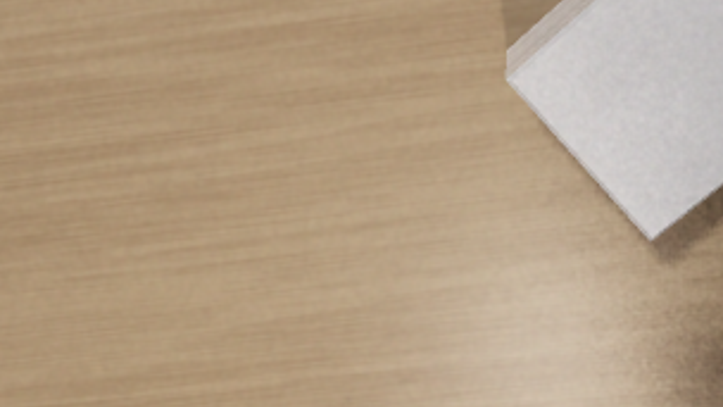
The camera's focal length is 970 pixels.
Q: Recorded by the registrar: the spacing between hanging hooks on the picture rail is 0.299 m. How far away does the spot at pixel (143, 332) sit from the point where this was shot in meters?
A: 0.223
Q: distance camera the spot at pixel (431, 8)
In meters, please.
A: 0.191
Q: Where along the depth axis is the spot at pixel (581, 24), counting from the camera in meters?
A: 0.159
